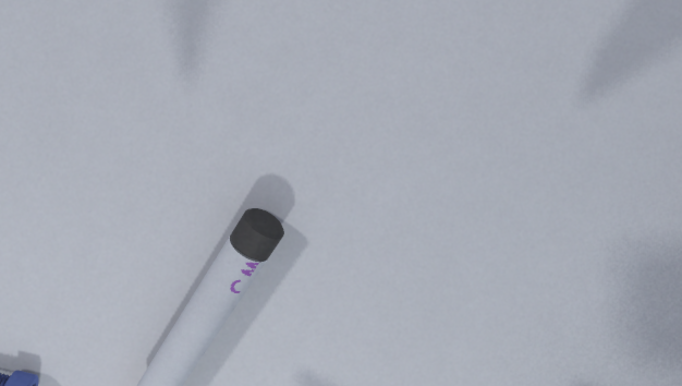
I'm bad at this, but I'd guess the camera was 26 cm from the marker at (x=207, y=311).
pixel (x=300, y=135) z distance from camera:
16 cm
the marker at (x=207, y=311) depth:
17 cm
